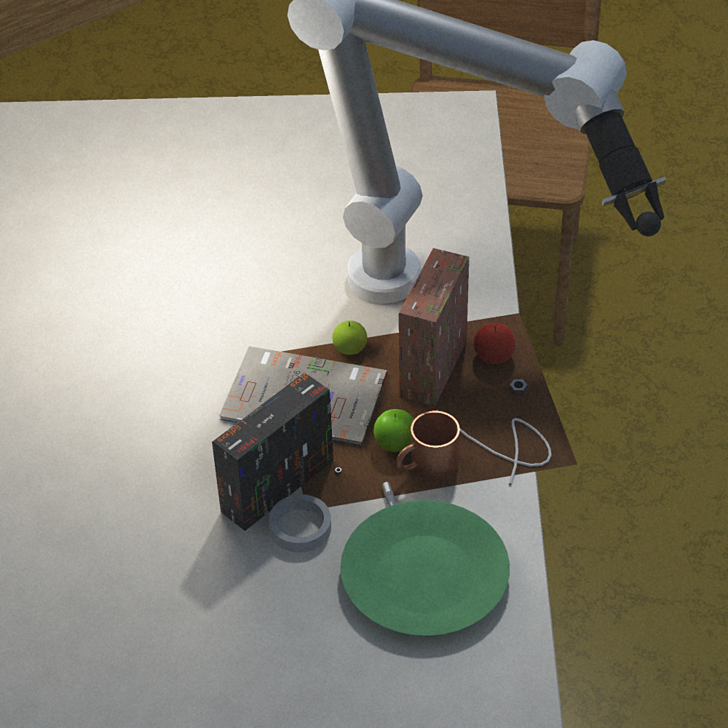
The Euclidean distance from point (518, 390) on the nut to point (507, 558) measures 0.37 m.
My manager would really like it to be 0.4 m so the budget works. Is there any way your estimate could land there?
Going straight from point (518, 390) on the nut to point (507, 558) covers 0.37 m.
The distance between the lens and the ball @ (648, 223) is 2.78 m.
